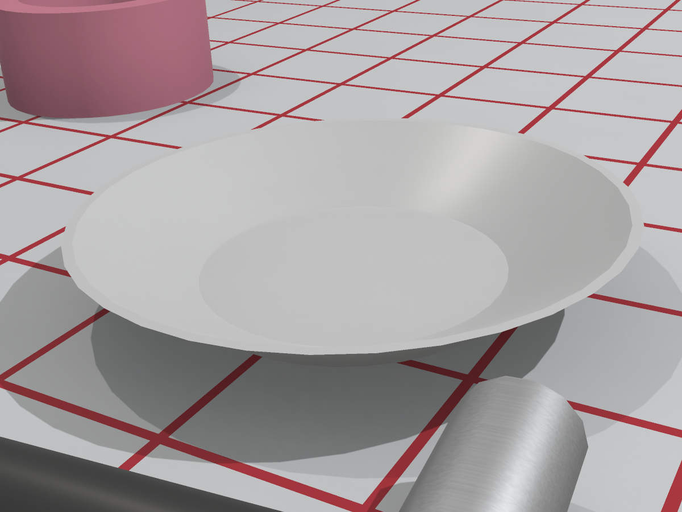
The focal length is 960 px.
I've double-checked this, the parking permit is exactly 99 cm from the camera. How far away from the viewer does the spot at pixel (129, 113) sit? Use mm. 446 mm
